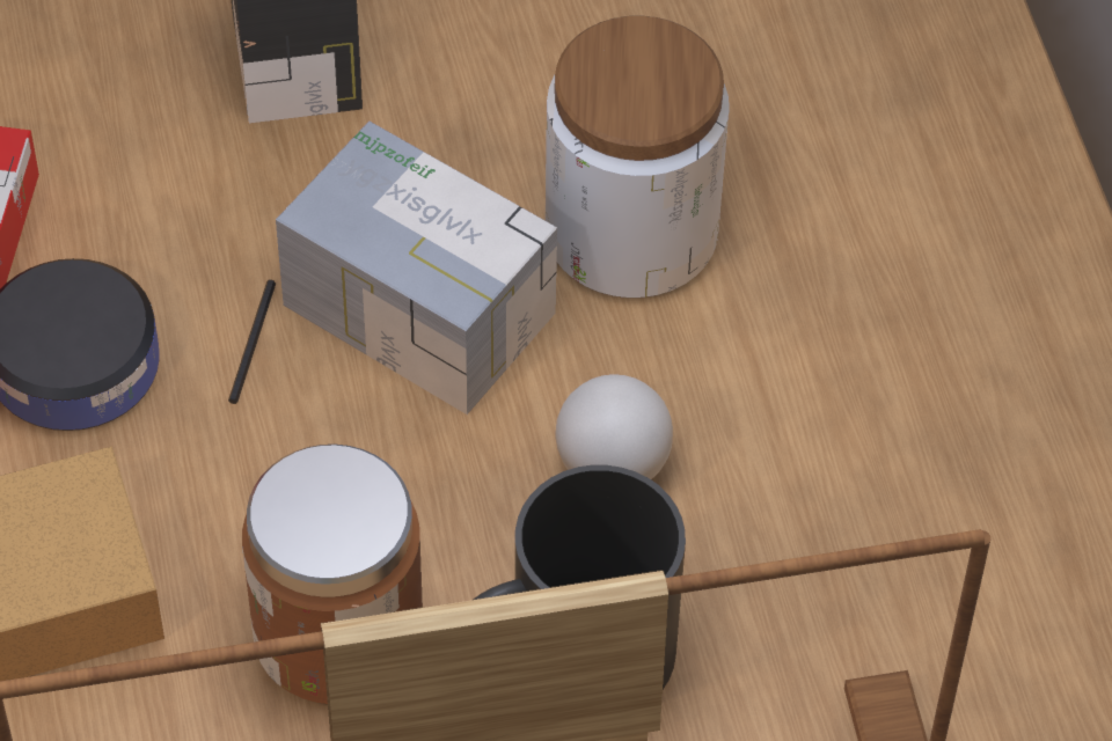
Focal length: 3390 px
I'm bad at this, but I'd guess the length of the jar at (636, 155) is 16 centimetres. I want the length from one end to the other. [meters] 0.14 meters.
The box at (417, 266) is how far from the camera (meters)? 1.63 meters.
